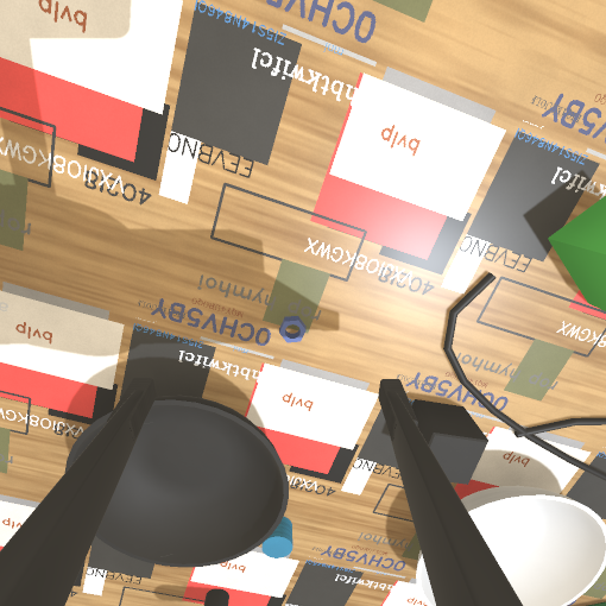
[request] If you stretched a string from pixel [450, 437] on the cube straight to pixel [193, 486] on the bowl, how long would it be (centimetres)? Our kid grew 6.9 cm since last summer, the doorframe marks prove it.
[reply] A string stretched from pixel [450, 437] on the cube to pixel [193, 486] on the bowl would measure 16.4 cm.
